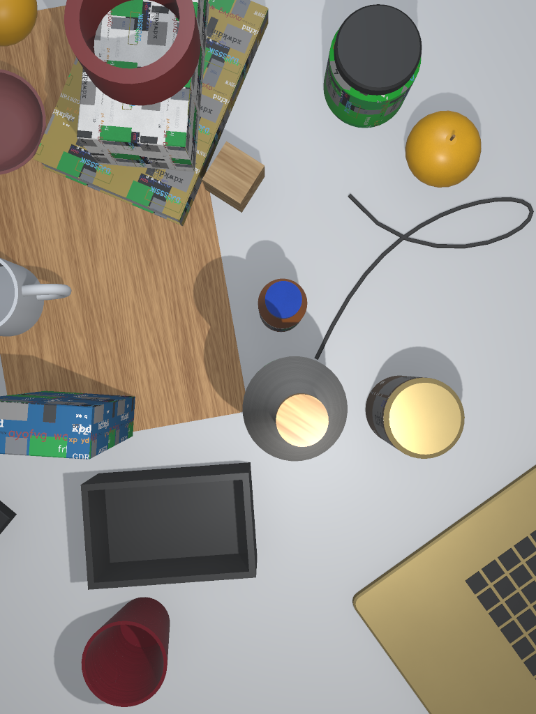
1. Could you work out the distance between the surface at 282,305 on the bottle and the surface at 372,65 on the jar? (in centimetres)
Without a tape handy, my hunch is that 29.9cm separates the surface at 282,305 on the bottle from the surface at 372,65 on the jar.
21.9
